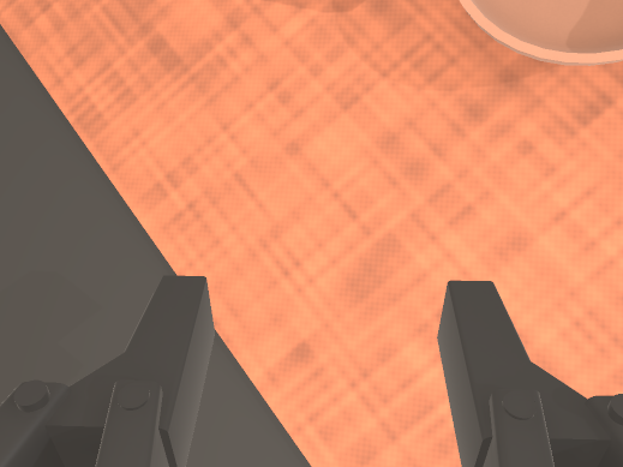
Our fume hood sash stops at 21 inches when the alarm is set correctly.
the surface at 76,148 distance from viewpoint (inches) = 9.1
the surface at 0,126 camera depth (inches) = 9.6
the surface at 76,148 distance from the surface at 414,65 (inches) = 5.3
